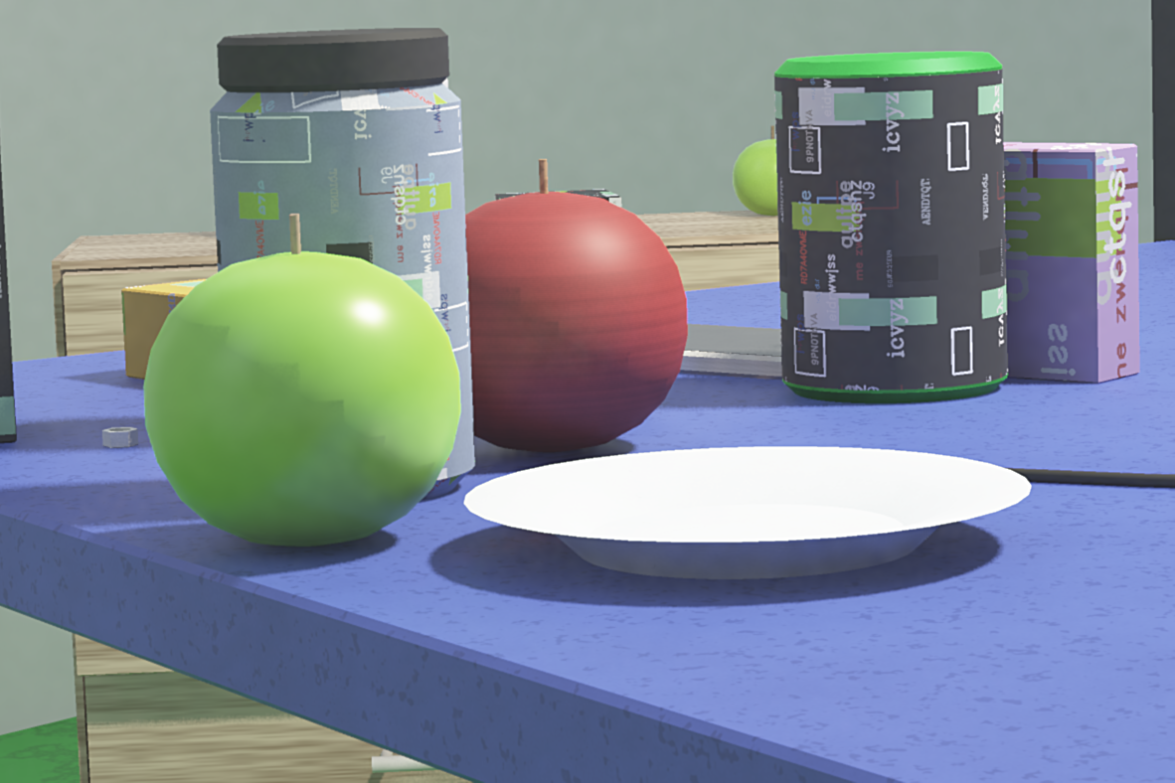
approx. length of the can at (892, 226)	11.2 cm
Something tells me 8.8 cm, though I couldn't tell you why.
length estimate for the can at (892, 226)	11.2 cm
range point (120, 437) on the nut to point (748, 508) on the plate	25.2 cm
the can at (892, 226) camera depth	105.4 cm
